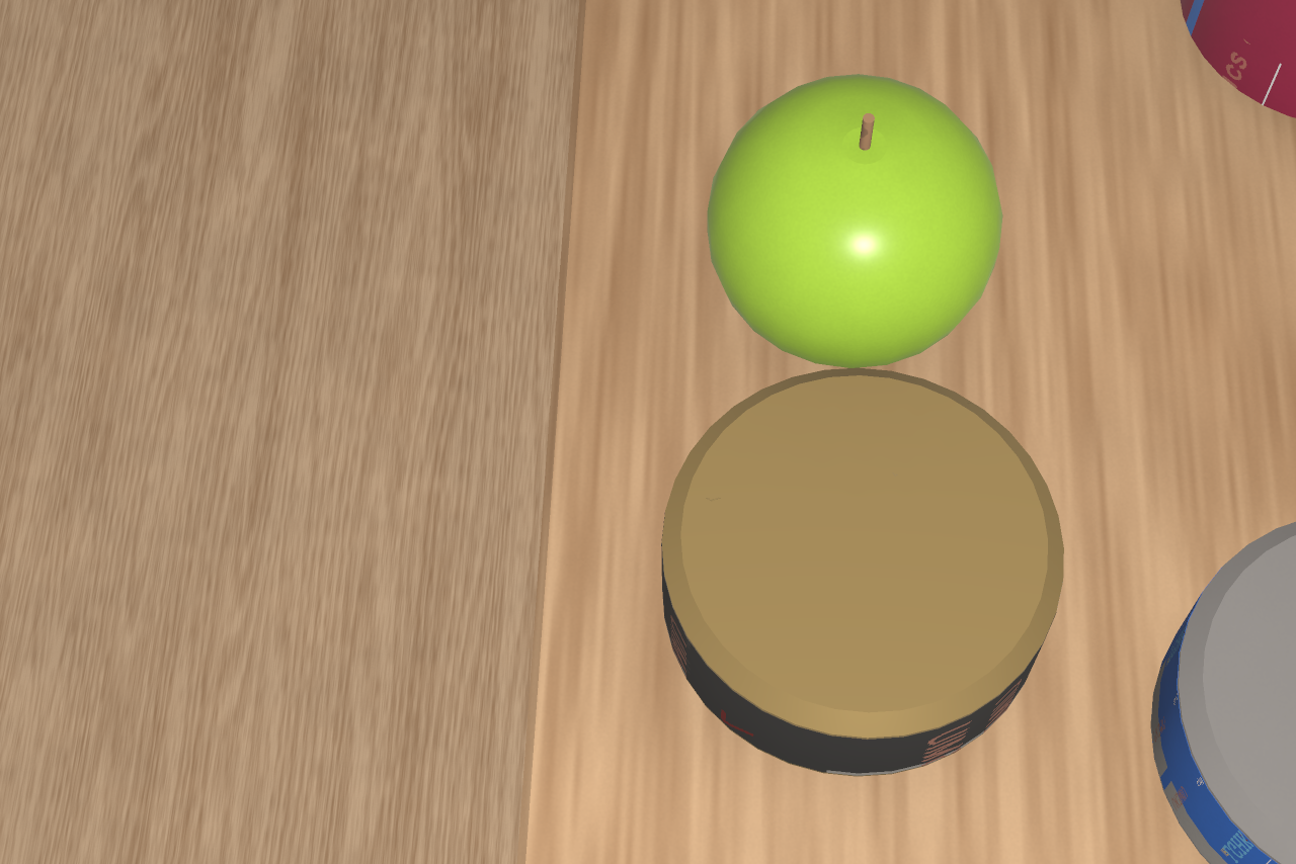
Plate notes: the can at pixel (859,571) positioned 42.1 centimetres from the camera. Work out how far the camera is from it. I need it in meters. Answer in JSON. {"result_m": 0.421}
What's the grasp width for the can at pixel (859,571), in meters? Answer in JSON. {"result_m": 0.083}
